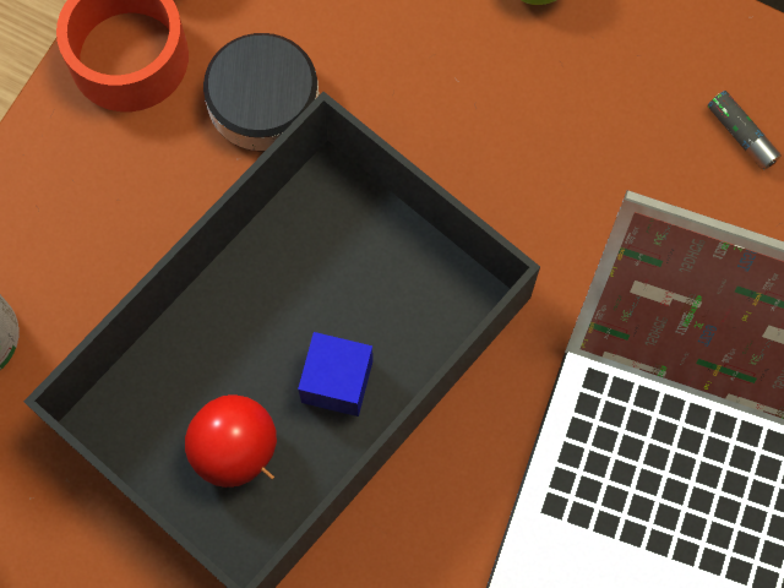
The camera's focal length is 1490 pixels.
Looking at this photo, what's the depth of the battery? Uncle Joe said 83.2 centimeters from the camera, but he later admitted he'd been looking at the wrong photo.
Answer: Roughly 111.6 centimeters.
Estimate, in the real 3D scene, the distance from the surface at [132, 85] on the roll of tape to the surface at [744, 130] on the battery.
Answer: Roughly 45.5 centimeters.
